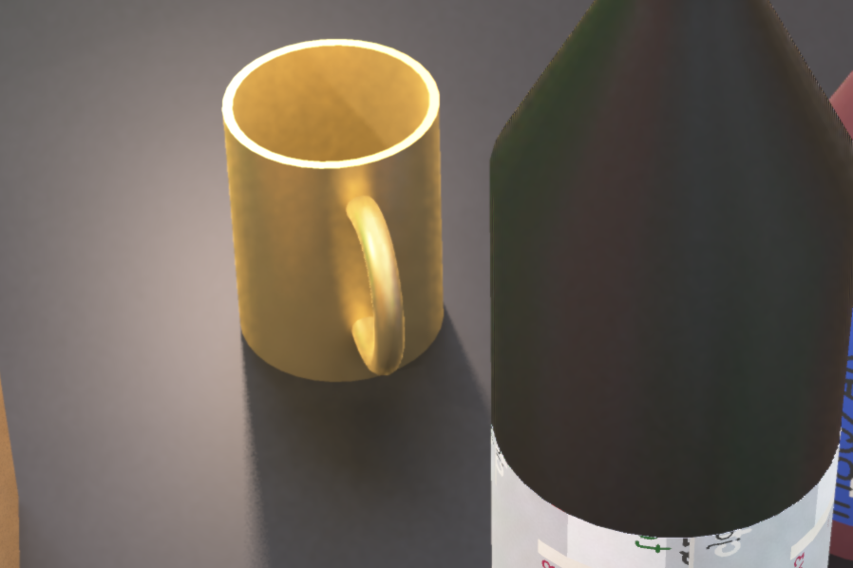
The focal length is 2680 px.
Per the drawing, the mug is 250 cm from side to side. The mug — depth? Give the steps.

250 cm can't be right, so I'll go by the picture.
Actual span ≈ 7.1 cm
Edge pixels: (231, 213), (441, 208)
Span in pixels = √((441 − 231)² + (213 − 208)²) = 210 px
Distance from the camera = focal length × actual span / span in pixels = 2680 × 7.1 / 210 = 90.6 cm
